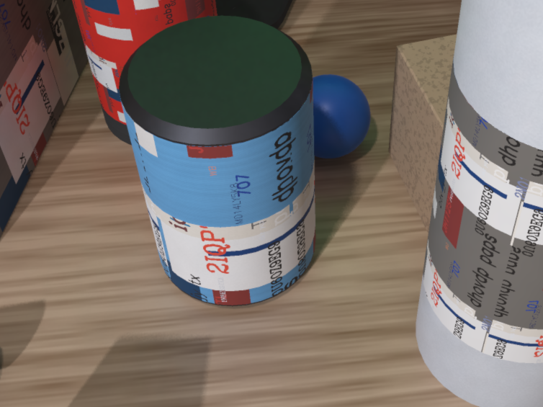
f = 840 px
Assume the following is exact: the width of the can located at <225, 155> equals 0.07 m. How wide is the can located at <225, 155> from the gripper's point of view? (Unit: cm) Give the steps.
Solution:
Real size = 7.0 cm (given)
So the width is 7.0 cm.
